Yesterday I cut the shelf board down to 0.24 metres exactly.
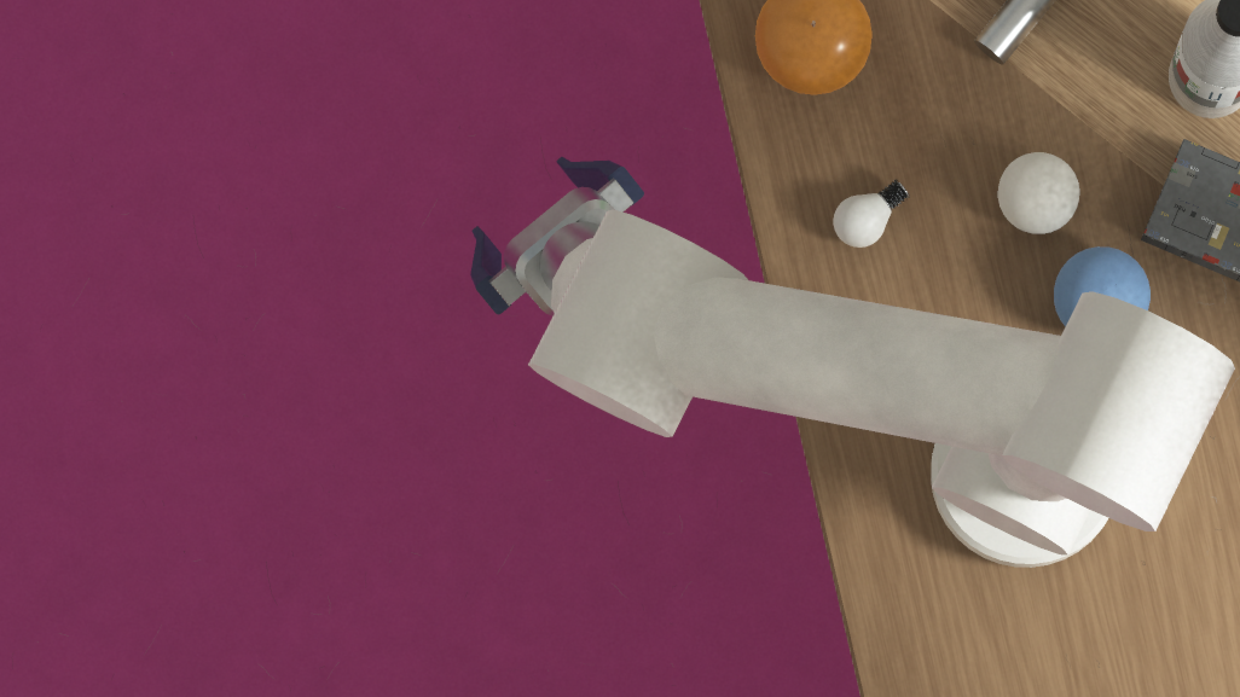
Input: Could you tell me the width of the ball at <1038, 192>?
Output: 0.05 metres
